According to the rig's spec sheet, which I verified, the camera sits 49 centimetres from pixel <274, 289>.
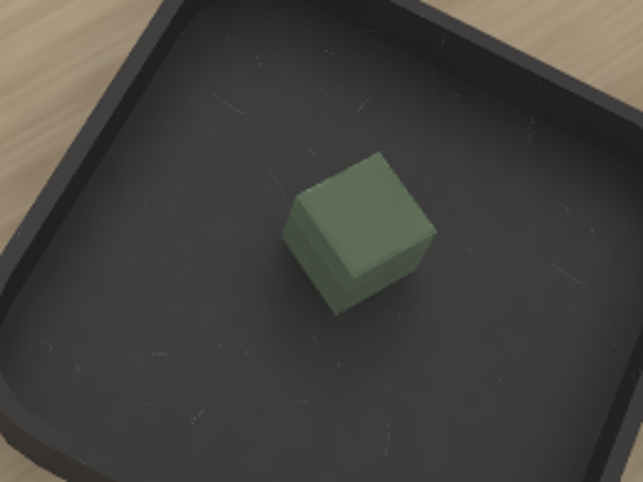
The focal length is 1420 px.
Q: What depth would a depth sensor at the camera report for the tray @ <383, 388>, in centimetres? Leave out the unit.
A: 48.2
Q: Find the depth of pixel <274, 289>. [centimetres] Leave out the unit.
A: 49
